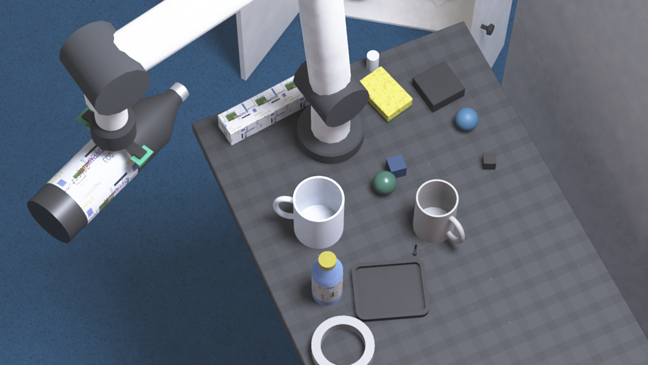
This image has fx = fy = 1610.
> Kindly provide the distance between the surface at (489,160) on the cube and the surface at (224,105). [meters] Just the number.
1.27
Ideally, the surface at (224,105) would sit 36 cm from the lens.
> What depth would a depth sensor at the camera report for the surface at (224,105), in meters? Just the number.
4
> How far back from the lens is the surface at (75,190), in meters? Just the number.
2.42
